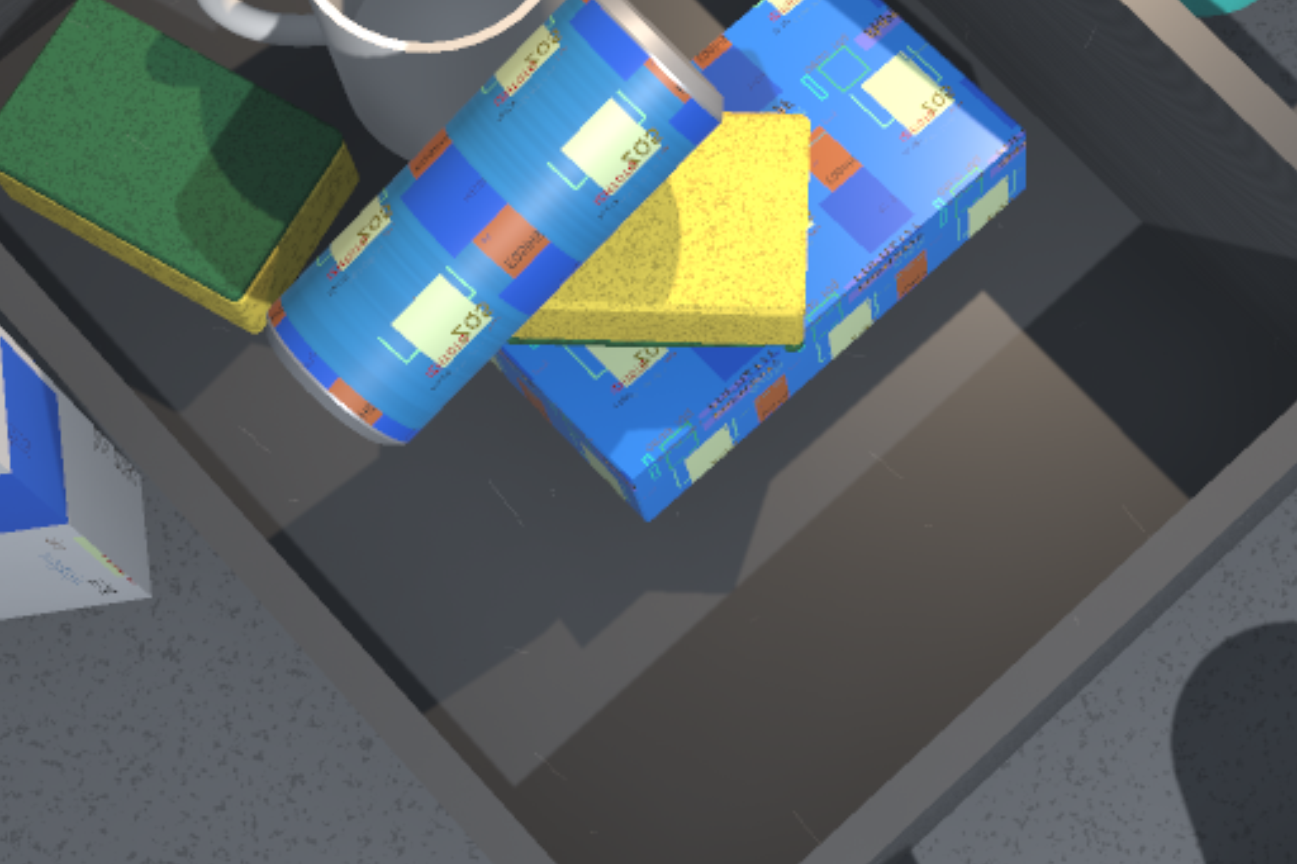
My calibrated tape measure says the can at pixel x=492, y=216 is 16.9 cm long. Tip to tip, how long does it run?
16.9 cm

